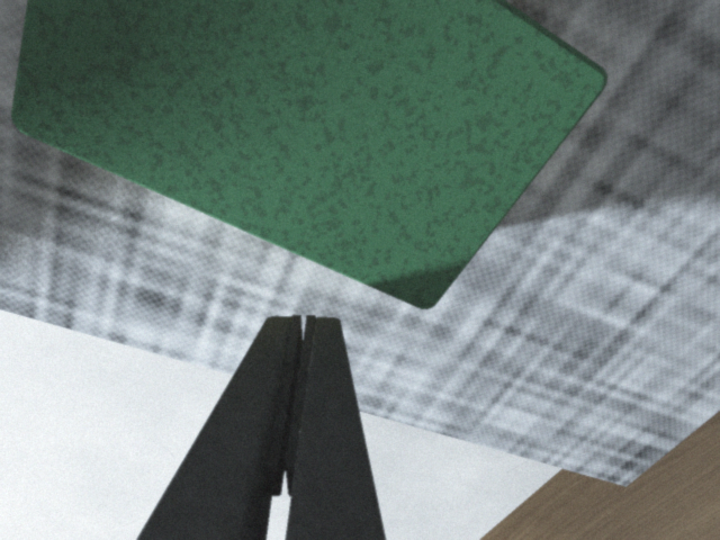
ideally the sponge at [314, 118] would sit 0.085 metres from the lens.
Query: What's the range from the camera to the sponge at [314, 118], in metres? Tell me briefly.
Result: 0.083 metres from the camera.
